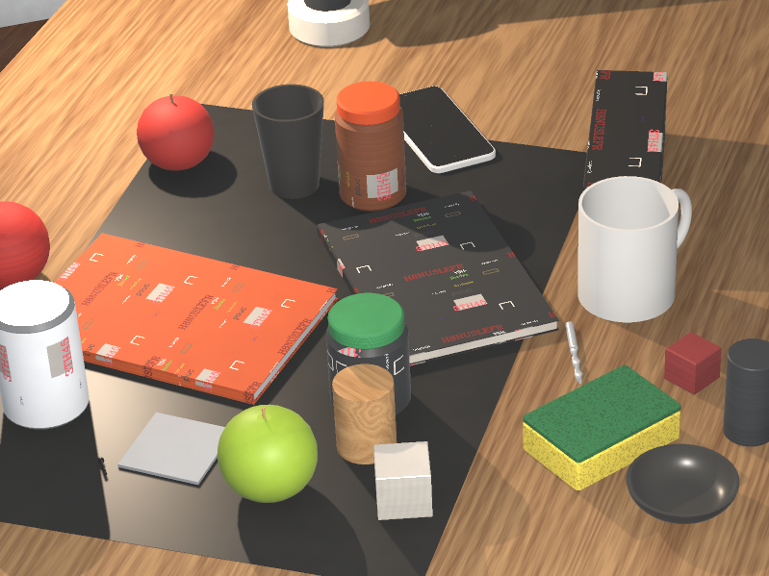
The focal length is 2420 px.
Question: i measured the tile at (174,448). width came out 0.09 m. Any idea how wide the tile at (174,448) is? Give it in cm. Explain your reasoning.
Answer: True size = 9.0 cm (given)
There's nothing to calculate: the width is 9.0 cm.
